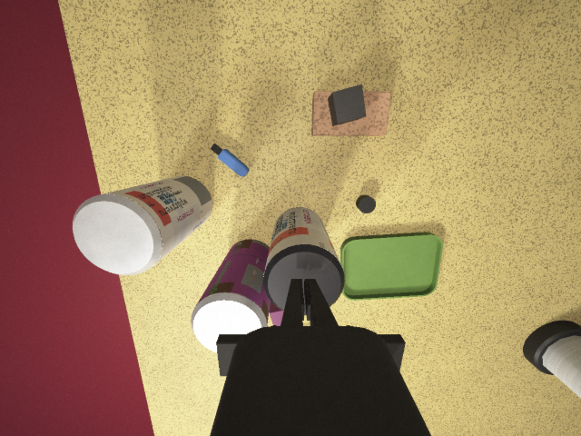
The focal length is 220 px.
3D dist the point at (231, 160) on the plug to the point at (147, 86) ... 12 centimetres
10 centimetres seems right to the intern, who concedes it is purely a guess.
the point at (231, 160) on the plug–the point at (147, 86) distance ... 12 centimetres
